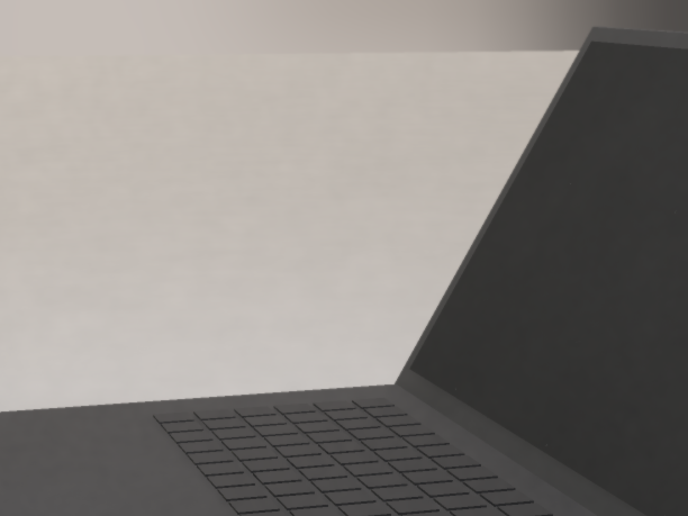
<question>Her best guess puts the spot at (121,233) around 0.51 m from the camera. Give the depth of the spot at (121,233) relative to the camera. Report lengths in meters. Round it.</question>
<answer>1.58</answer>
